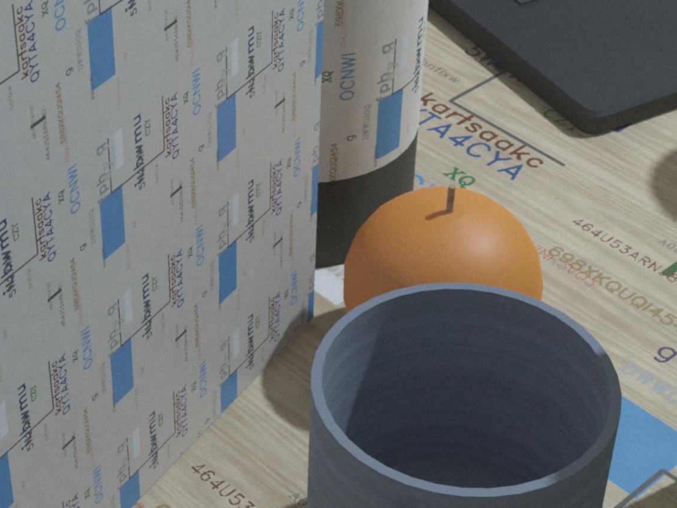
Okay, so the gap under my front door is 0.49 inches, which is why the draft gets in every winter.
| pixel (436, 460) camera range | 21.3 inches |
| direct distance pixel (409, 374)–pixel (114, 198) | 4.6 inches |
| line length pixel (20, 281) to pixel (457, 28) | 14.8 inches |
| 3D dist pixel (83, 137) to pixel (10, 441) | 3.4 inches |
